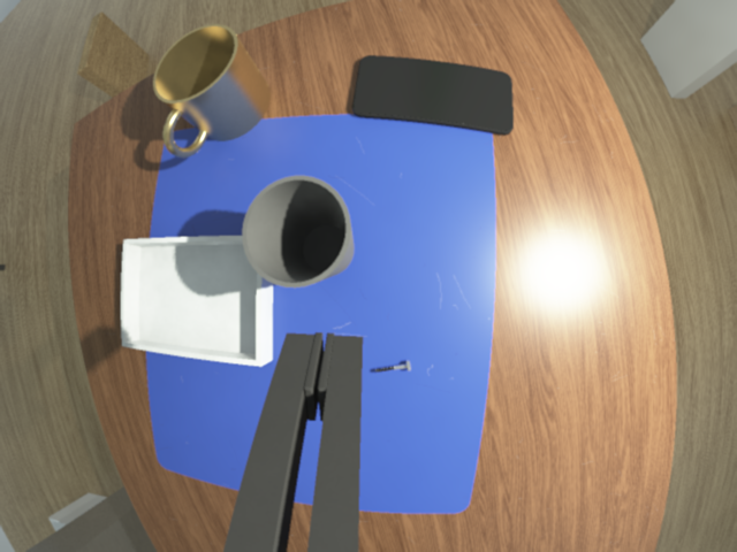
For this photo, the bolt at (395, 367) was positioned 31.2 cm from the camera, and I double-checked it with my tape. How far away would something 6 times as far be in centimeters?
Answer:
187.2 cm
